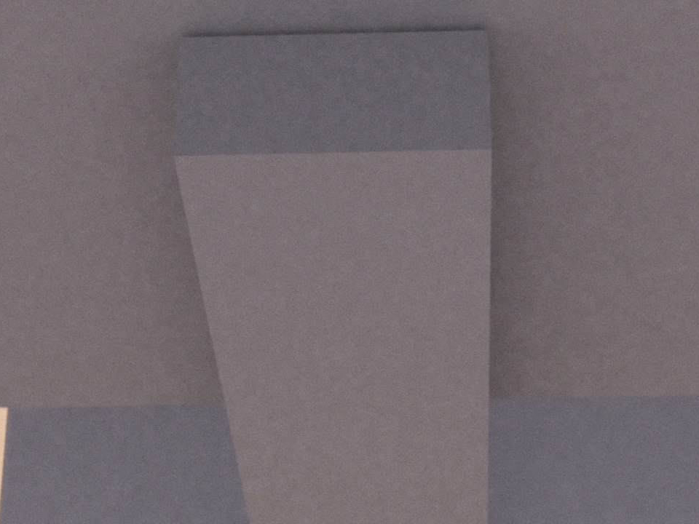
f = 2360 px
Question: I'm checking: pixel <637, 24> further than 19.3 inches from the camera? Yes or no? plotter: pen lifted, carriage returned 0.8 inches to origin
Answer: No.

